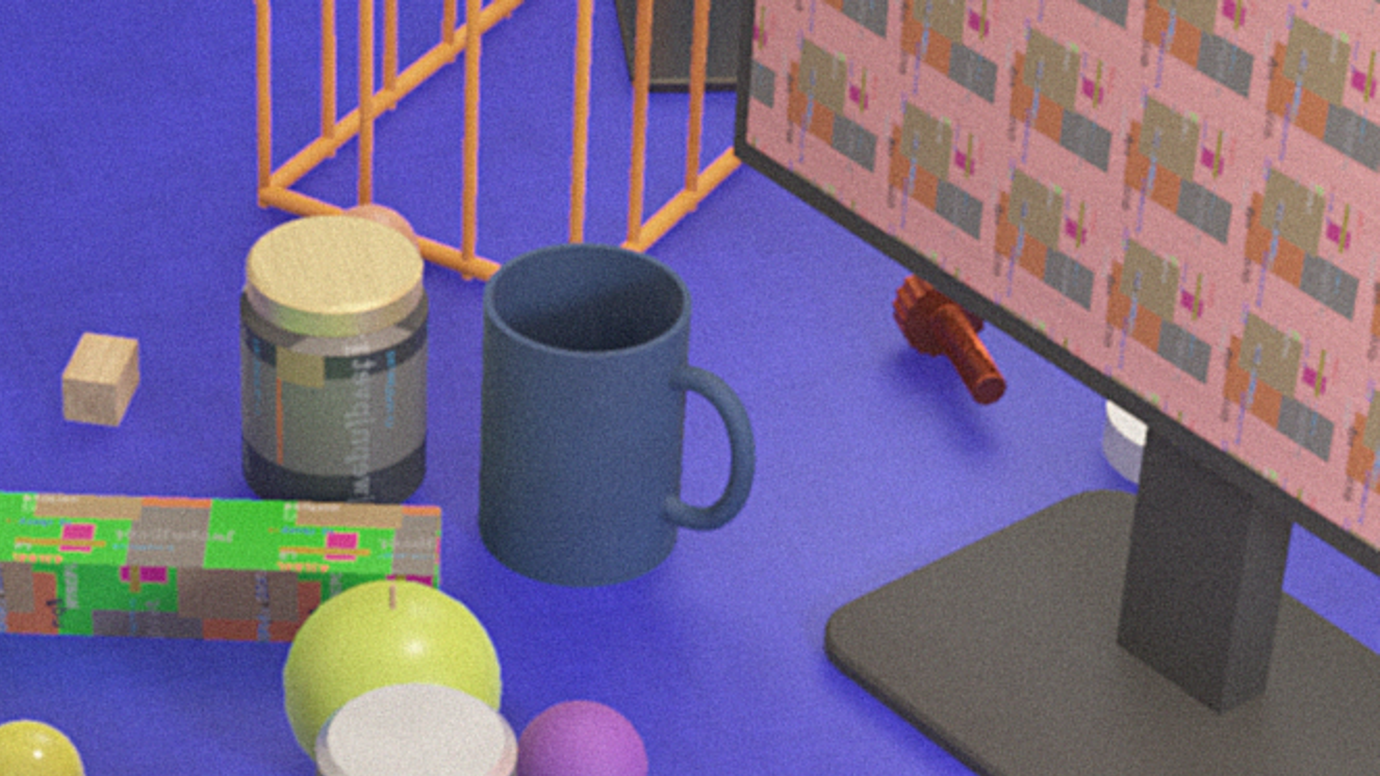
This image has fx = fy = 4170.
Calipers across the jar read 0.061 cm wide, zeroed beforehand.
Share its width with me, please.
I think there's been a mix-up: it looks like 7 cm, not 0.061 cm.
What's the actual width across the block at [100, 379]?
3 cm
